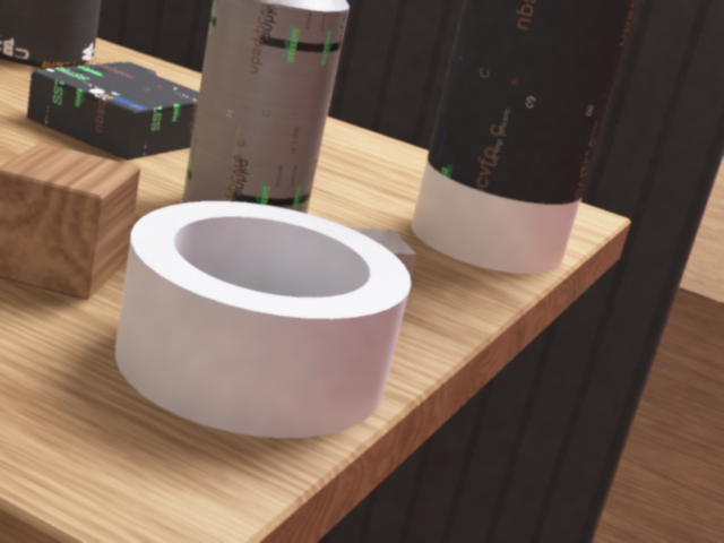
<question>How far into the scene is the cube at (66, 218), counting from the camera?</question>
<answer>The cube at (66, 218) sits about 0.465 meters away.</answer>
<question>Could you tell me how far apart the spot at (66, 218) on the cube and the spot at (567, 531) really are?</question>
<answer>~0.792 meters</answer>
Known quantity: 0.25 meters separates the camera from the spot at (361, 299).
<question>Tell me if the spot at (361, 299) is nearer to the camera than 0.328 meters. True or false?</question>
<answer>True</answer>
